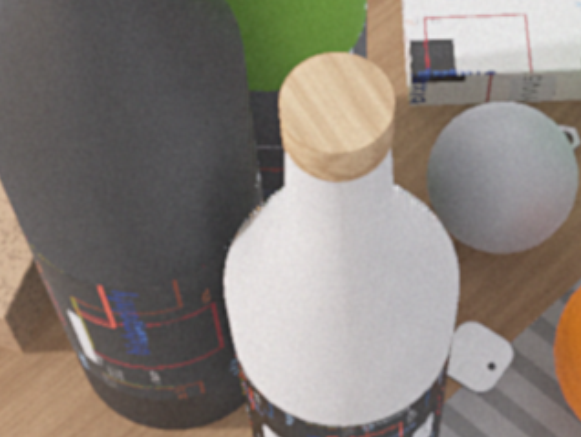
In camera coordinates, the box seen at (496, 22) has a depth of 75 centimetres.
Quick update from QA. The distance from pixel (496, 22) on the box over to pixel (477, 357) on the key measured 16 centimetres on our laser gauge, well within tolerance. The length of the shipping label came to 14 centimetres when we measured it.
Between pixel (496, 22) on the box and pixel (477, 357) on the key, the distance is 16 centimetres.
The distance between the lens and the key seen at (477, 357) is 72 centimetres.
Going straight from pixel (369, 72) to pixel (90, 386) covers 33 centimetres.
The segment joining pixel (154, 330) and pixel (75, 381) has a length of 13 centimetres.
